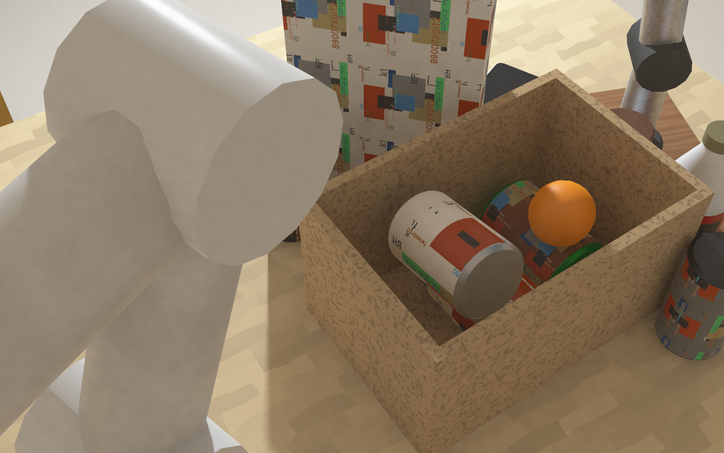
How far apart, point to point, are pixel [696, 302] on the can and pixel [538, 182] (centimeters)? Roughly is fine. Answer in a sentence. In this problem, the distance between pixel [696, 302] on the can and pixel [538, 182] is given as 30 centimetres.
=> Measured in 3D, the distance from pixel [696, 302] on the can to pixel [538, 182] is 30 centimetres.
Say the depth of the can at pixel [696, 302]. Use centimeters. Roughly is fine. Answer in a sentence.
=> The camera is separated from the can at pixel [696, 302] by 97 centimetres.
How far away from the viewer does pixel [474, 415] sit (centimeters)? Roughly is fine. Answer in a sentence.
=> Pixel [474, 415] is at a depth of 96 centimetres.
